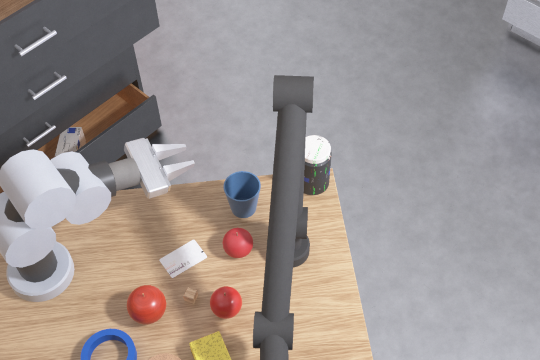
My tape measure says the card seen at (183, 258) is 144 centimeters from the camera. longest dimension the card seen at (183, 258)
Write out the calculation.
Distance = 144.0 cm (as stated)
Edge pixels: (165, 269), (200, 248)
Size in the image = √((200 − 165)² + (269 − 248)²) = 41 px
Focal length ≈ 740 px
Real size = distance × size in the image ÷ focal length = 144.0 × 41 ÷ 740 = 8.0 cm
